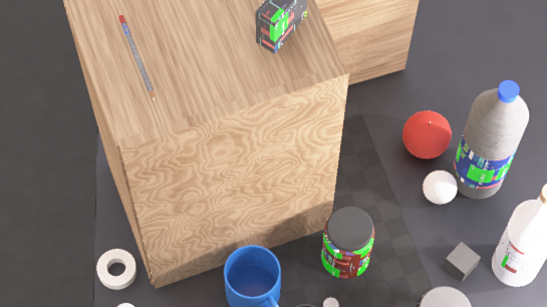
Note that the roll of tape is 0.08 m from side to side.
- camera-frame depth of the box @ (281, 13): 1.97 m
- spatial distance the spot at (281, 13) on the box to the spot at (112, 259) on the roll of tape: 0.85 m
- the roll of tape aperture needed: 0.08 m
